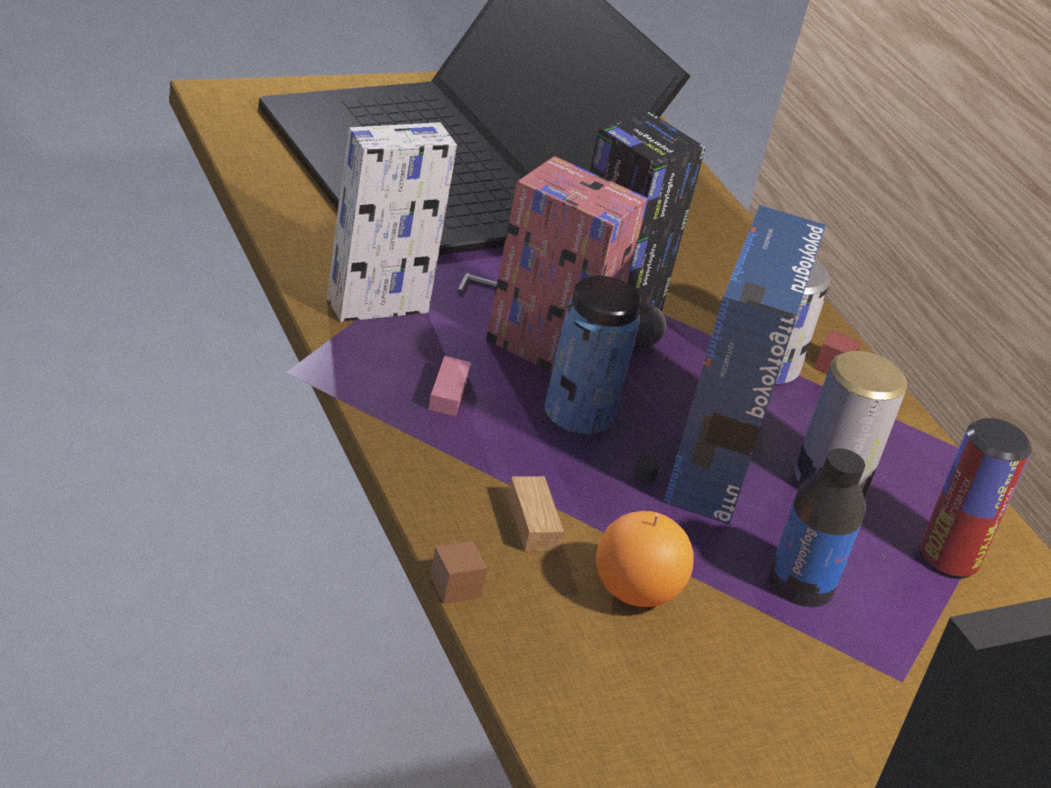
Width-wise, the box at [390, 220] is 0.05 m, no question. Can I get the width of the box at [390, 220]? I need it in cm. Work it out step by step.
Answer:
True span ≈ 5.0 cm (as stated)
Answer: 5.0 cm
